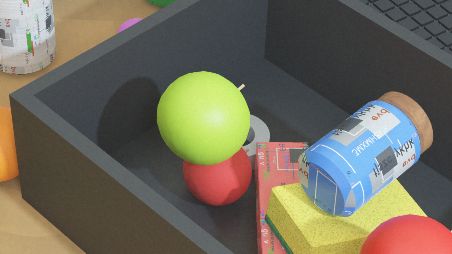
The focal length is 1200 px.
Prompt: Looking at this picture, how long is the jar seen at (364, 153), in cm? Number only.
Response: 11.1

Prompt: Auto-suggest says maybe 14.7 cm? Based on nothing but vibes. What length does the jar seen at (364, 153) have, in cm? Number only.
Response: 11.1

